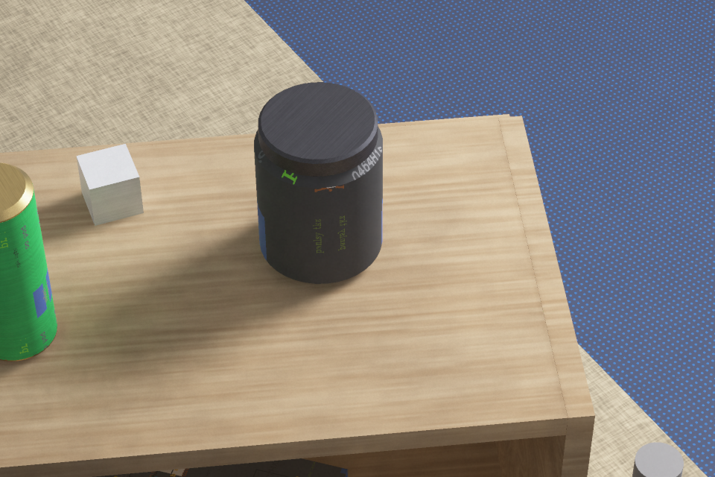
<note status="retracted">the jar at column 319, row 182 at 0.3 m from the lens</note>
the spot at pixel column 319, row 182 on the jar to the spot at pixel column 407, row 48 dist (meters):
2
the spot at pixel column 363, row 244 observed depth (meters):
1.3
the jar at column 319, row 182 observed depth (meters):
1.2
